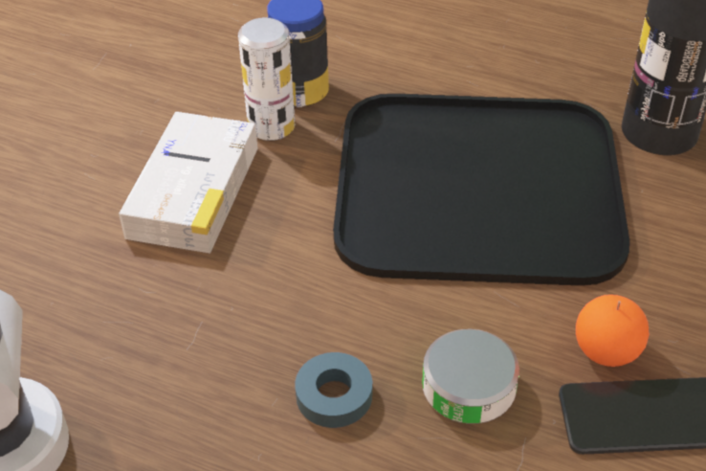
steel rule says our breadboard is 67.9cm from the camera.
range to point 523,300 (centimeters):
102.9
